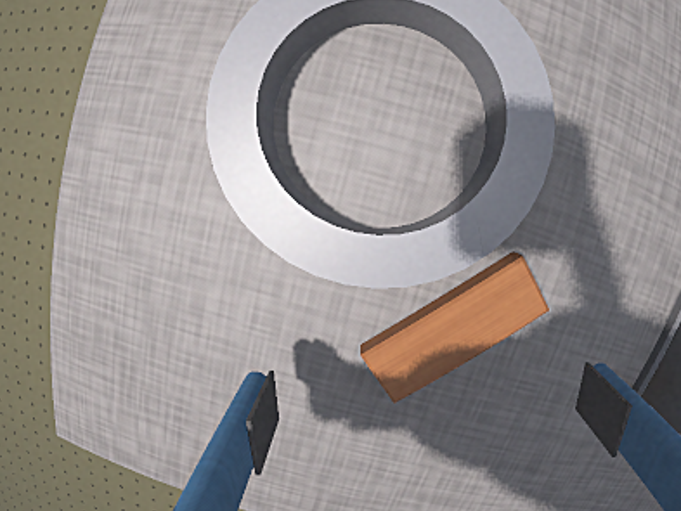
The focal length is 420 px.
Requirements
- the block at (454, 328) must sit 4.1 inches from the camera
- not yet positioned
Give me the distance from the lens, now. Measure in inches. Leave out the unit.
5.5

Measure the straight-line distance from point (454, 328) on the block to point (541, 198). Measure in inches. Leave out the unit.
2.3

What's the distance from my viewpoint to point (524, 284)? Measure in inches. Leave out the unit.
5.3

